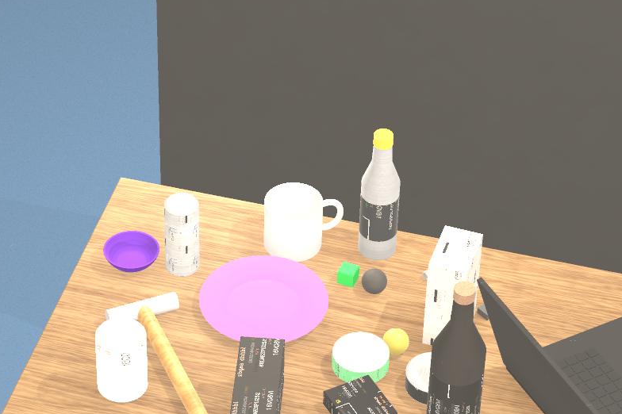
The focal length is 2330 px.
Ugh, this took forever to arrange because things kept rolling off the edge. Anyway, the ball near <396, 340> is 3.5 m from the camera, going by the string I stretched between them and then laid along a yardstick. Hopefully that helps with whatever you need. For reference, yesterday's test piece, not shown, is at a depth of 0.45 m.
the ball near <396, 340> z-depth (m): 3.5
